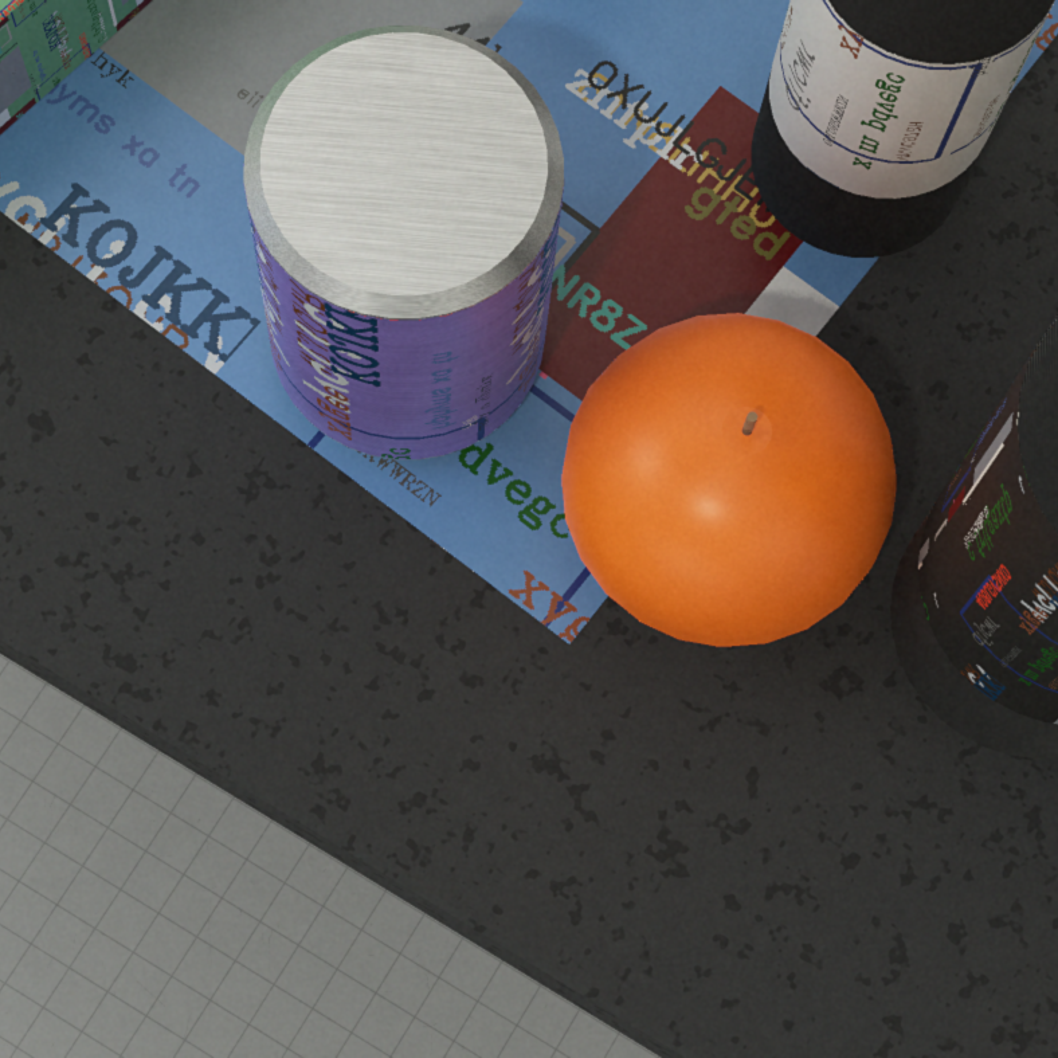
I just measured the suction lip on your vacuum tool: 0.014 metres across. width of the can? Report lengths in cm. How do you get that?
Depth ≈ 57.5 cm
Edges: (254, 243), (556, 243)
Span in the image = 556 − 254 = 302 px
Focal length ≈ 2520 px
Physical span = depth × span in the image / focal length = 57.5 × 302 / 2520 = 6.9 cm
